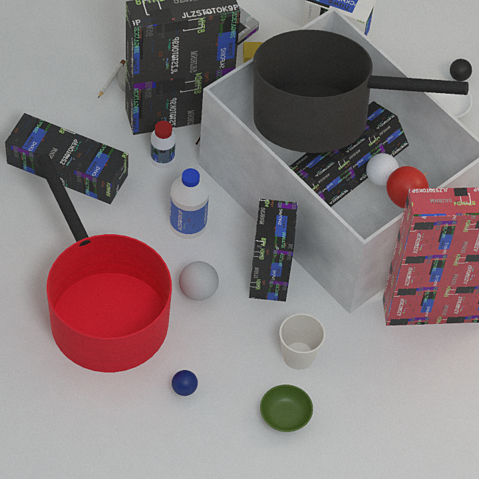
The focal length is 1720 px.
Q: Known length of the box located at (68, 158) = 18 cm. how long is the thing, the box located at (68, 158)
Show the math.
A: True span ≈ 18.0 cm, as given
No estimate is needed, so the answer is 18.0 cm.
